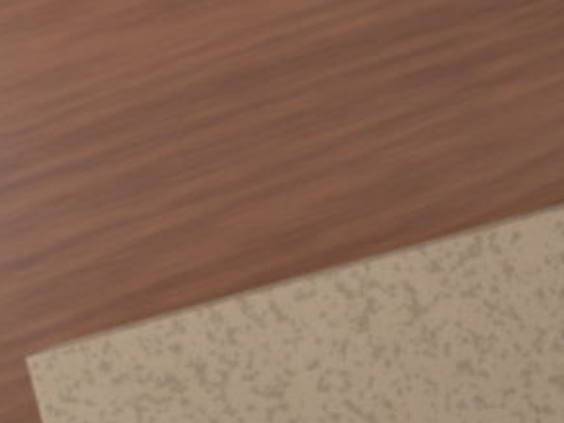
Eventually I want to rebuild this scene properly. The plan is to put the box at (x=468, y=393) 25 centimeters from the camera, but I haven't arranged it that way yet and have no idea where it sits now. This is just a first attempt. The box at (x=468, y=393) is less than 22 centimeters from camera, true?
Yes

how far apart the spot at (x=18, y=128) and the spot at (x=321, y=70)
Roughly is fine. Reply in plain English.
~7 centimeters

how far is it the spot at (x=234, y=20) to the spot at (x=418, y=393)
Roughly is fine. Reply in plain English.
It comes to 10 centimeters.

